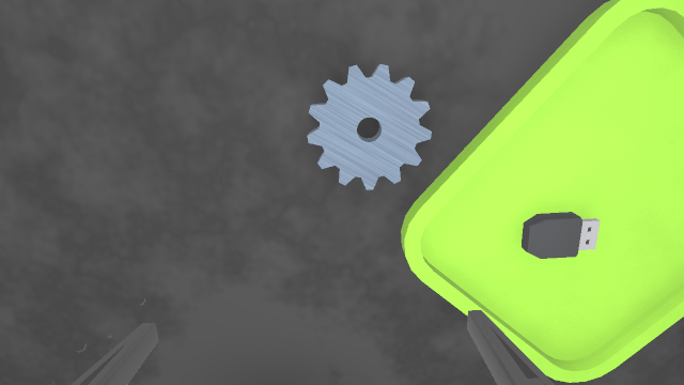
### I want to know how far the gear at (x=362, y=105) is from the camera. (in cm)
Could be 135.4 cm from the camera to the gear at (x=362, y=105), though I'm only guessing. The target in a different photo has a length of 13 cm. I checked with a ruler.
14.1 cm

